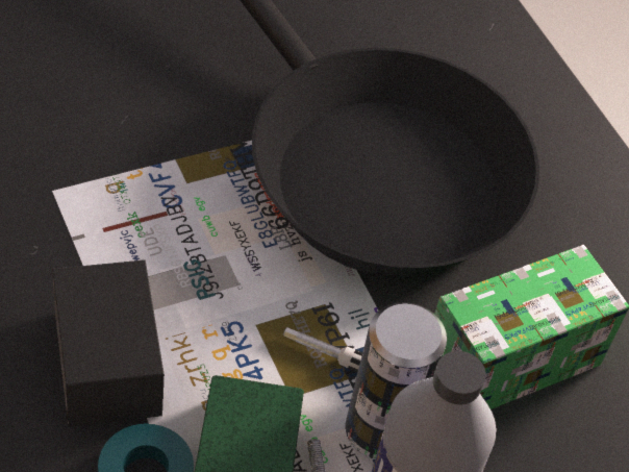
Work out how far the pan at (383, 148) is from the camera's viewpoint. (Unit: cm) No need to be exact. 122
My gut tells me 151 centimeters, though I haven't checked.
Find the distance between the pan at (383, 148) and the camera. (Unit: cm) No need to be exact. 122
